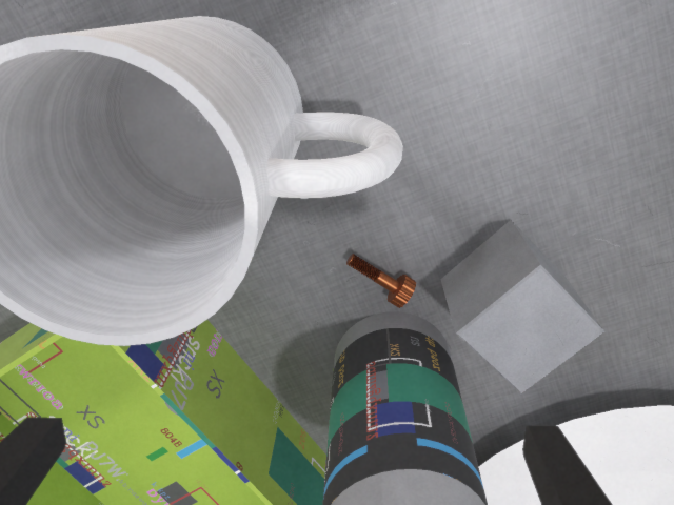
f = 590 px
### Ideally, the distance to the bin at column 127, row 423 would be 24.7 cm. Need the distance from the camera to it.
30.6 cm

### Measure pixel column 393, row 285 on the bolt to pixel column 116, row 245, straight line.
11.8 cm

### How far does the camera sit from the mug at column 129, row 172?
23.4 cm

